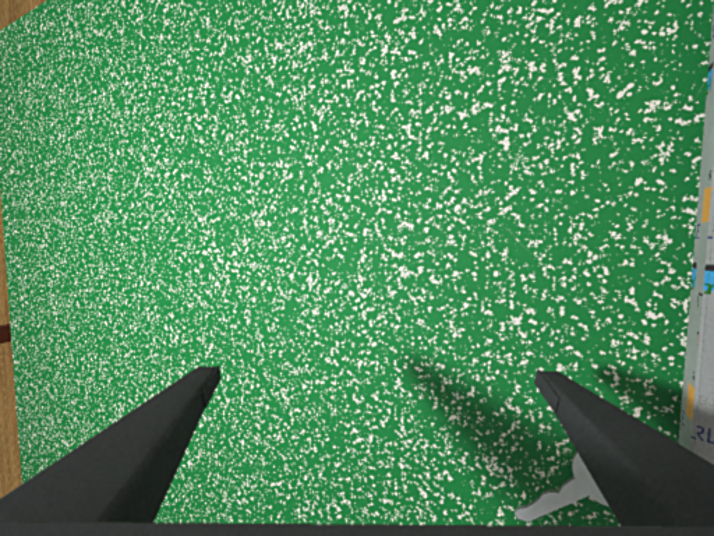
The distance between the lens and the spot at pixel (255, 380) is 25 centimetres.
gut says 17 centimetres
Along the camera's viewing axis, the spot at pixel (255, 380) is 25 centimetres out.
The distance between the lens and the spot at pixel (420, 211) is 18 centimetres.
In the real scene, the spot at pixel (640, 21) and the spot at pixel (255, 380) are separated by 26 centimetres, point to point.
